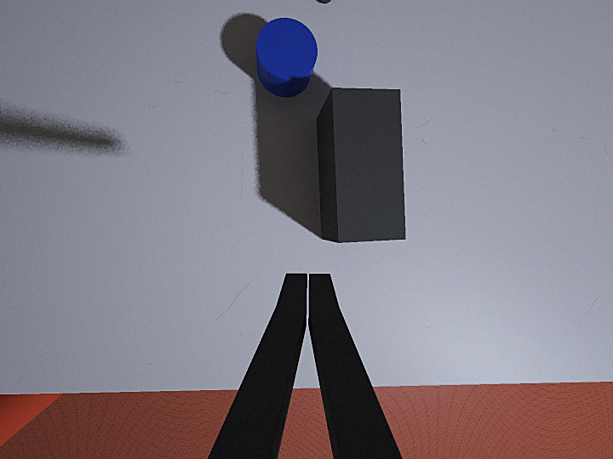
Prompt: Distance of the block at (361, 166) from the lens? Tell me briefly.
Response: The block at (361, 166) sits about 20 centimetres away.

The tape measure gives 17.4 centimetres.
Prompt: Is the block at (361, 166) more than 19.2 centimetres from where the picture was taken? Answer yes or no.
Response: no

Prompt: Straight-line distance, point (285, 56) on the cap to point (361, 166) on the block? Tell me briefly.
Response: I get 9 centimetres.

